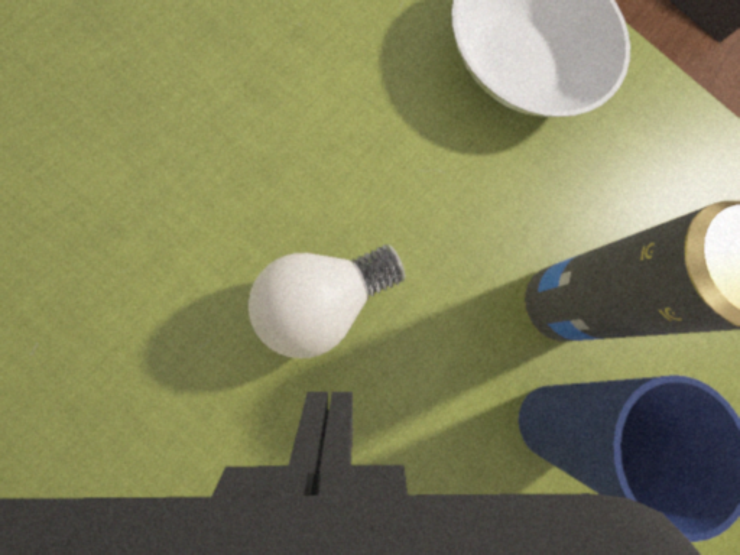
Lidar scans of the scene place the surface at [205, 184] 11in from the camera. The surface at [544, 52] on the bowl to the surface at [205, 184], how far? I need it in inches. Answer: 11.1
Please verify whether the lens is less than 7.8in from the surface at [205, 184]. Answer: no
